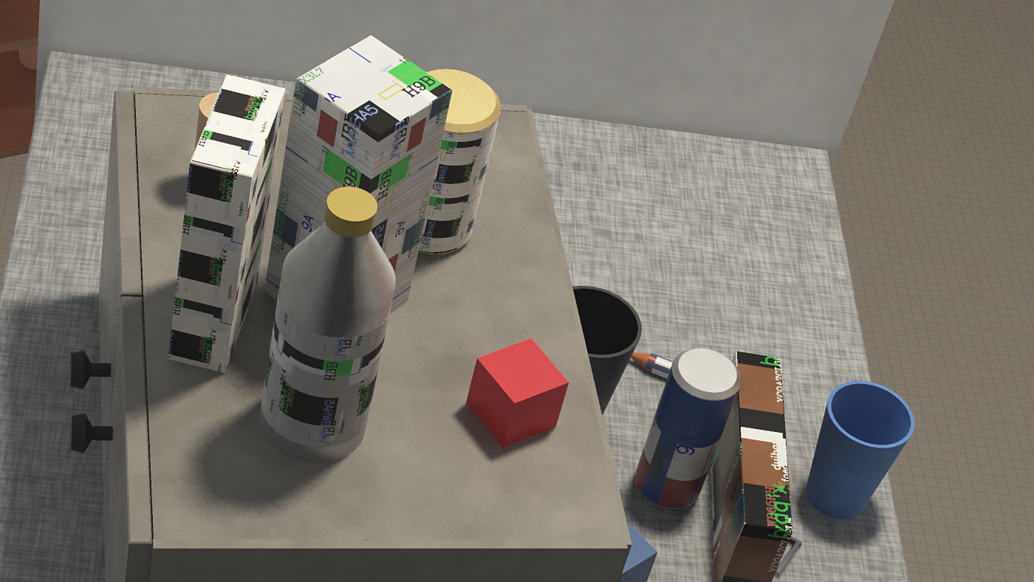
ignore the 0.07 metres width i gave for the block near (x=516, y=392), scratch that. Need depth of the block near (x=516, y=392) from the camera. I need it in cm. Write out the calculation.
Actual size ≈ 6.1 cm
Opposite edges: (481, 421), (552, 363)
Apparent size = √((552 − 481)² + (421 − 363)²) = 92 px
Focal length ≈ 2220 px
Distance = focal length × actual size / apparent size = 2220 × 6.1 / 92 = 147.2 cm
